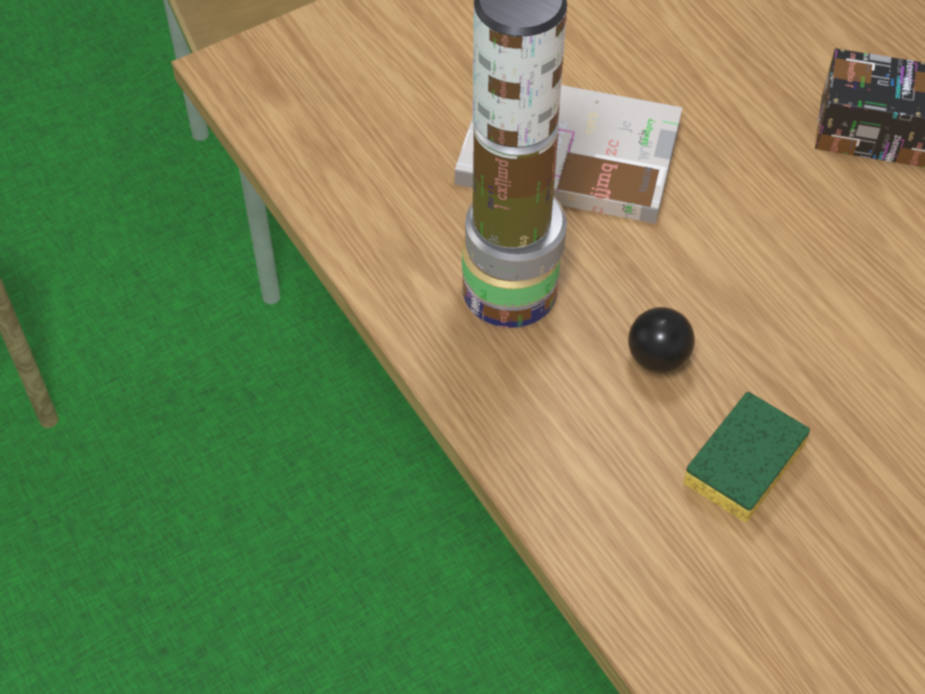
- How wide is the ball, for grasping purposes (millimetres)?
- About 55 millimetres
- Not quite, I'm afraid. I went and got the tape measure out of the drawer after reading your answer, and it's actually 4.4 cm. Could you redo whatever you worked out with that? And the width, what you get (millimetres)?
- 44 millimetres
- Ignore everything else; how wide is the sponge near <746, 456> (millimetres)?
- About 51 millimetres
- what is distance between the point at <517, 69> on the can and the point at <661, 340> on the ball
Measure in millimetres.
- About 235 millimetres
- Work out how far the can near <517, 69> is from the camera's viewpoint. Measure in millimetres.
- About 849 millimetres
